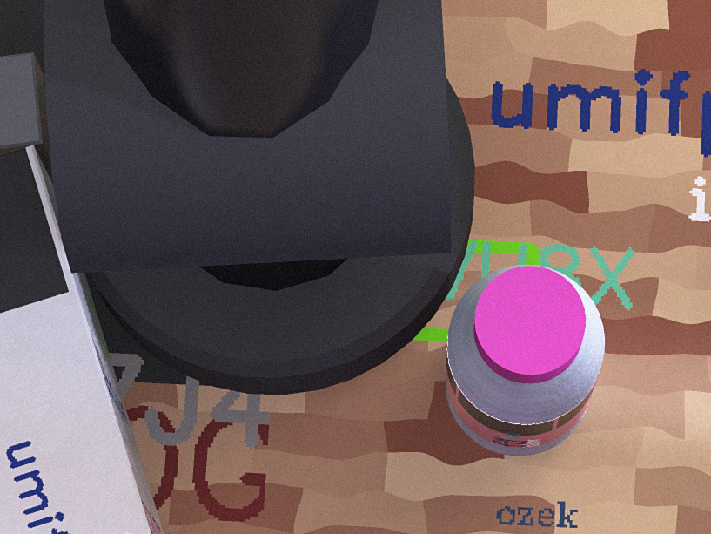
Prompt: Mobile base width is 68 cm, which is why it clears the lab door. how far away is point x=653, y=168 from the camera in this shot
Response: Relative to the camera, point x=653, y=168 sits at a depth of 85.6 cm.

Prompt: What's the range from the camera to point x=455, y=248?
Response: Along the camera's viewing axis, point x=455, y=248 is 81.8 cm out.

